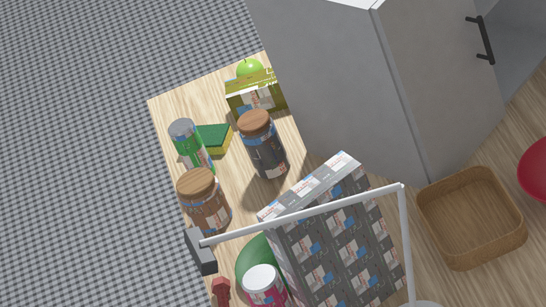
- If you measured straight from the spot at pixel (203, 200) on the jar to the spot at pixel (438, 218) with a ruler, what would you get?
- about 0.44 meters
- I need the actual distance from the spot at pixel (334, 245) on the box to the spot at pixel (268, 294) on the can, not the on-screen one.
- about 0.15 meters
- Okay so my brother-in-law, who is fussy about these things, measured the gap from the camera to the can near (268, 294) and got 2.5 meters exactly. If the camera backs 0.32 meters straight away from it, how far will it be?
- 2.82 meters
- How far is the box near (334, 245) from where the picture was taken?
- about 2.43 meters
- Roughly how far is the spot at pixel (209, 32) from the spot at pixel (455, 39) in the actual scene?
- about 2.06 meters
